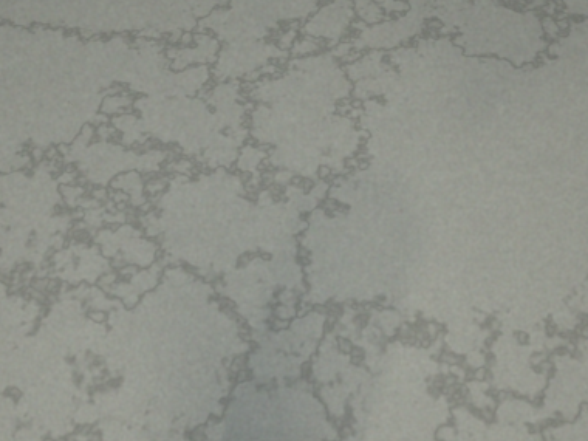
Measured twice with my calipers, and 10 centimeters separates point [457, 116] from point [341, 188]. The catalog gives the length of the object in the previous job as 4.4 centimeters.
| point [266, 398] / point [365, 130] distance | 19.6 centimeters |
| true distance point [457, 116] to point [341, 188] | 10 centimeters |
